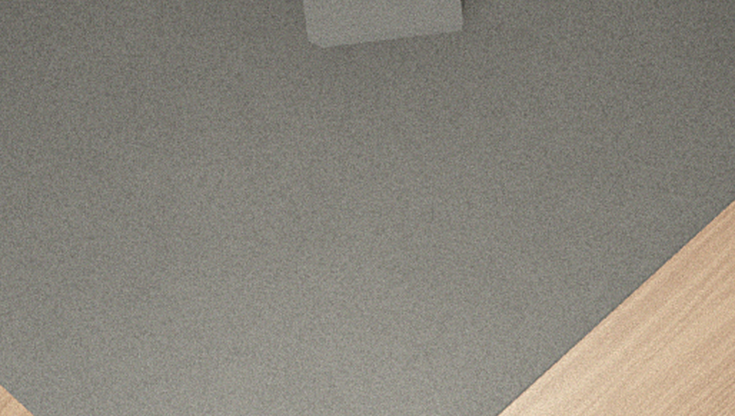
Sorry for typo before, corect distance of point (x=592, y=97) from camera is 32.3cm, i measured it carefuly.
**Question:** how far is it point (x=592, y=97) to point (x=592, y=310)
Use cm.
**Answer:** 8.7cm

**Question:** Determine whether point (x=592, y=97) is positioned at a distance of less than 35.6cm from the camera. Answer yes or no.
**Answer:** yes

